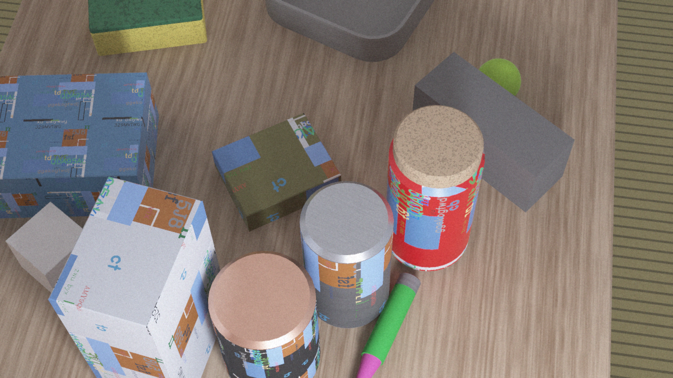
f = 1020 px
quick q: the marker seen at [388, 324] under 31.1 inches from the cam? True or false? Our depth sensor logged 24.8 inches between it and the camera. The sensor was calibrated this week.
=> True
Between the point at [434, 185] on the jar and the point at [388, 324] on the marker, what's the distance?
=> 4.2 inches
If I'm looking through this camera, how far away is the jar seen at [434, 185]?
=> 22.5 inches
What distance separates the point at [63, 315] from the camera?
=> 20.7 inches
